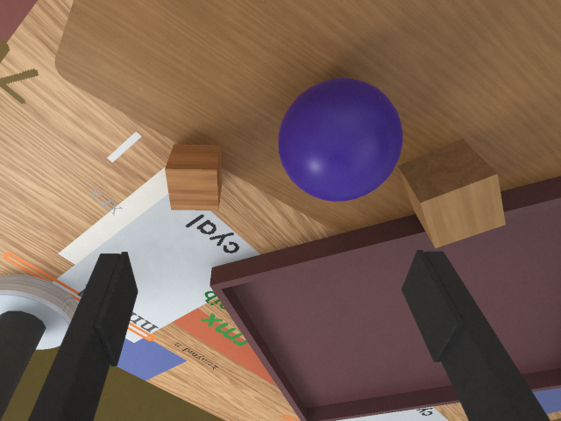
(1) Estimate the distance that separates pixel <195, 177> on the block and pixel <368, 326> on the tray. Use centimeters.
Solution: 24.7 centimetres
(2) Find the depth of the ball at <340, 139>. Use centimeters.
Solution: 17.3 centimetres
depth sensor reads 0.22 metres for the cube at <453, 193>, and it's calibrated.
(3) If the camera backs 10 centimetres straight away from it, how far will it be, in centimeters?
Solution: 32 centimetres
